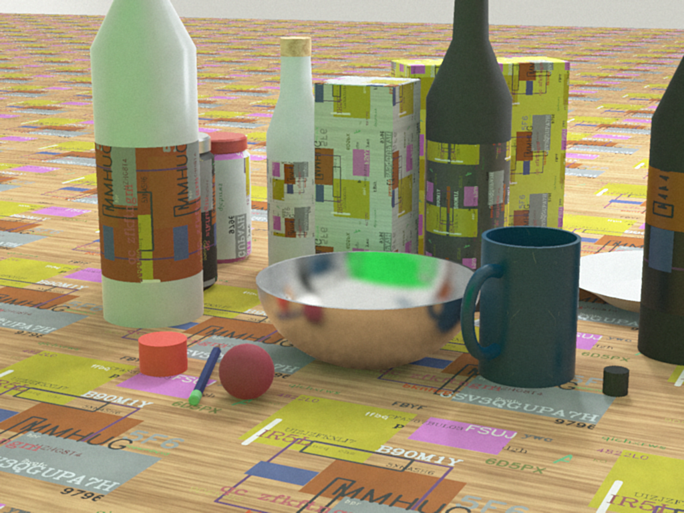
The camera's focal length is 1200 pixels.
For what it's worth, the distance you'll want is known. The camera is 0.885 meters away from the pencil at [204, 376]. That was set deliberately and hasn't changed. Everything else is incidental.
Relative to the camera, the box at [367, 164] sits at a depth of 1.026 meters.
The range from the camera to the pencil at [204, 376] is 0.885 meters.
